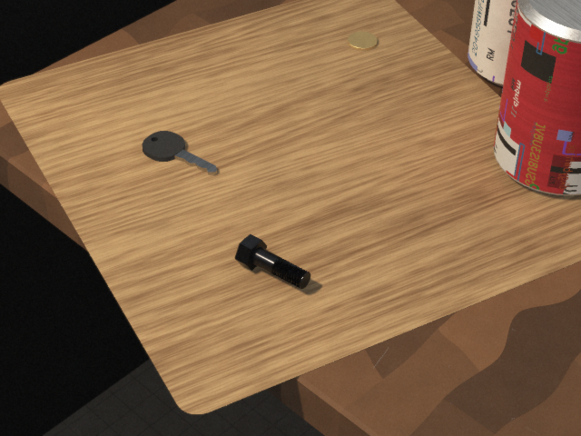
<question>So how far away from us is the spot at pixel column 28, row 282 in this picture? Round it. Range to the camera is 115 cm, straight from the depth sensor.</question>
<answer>115 cm.</answer>
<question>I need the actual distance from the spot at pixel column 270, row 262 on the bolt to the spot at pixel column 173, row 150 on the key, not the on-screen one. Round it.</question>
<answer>About 10 cm.</answer>
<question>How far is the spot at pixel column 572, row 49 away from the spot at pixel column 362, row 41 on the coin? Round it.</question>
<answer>About 17 cm.</answer>
